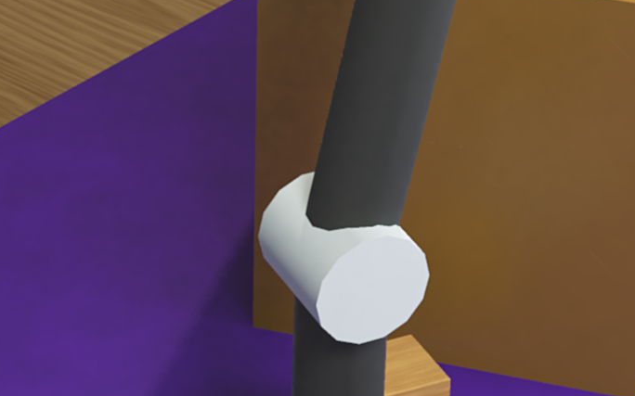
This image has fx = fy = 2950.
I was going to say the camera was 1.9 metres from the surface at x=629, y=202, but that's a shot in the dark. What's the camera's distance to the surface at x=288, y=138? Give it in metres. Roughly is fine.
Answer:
1.4 metres
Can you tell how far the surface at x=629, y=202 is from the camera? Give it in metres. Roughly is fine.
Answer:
1.4 metres
